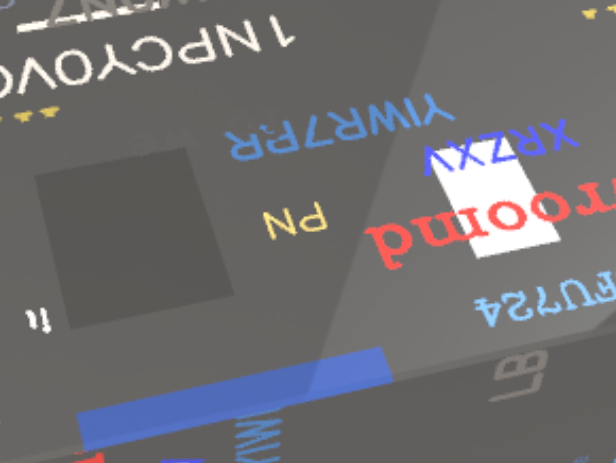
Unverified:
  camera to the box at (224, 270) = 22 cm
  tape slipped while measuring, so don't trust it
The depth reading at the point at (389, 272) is 22.7 cm.
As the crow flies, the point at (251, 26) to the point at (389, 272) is 5.8 cm.
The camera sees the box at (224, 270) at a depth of 22.5 cm.
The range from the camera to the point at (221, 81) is 25.2 cm.
